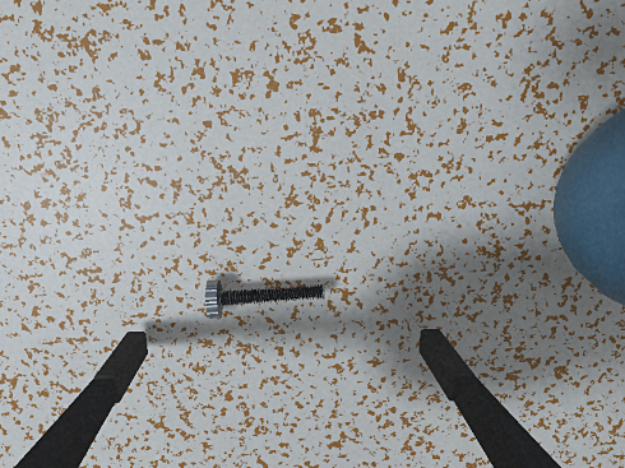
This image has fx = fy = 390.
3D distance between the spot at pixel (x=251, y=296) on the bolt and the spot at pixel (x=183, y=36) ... 9.4 cm.
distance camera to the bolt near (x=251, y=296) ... 14.2 cm.
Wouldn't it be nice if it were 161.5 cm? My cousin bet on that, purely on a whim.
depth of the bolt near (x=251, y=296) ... 14.2 cm.
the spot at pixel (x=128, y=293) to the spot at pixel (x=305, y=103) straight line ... 10 cm.
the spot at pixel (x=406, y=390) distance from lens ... 16.8 cm.
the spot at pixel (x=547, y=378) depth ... 17.2 cm.
